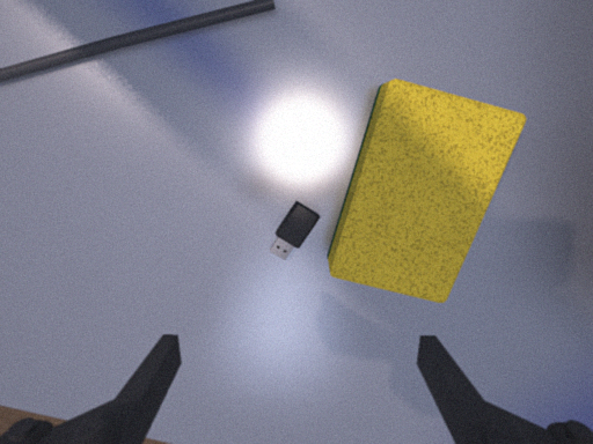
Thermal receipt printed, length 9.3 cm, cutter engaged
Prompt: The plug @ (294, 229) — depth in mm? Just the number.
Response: 212

